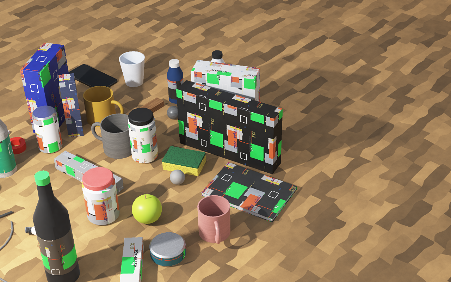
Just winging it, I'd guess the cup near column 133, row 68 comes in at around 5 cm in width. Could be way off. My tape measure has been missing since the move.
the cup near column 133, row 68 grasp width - 7 cm.
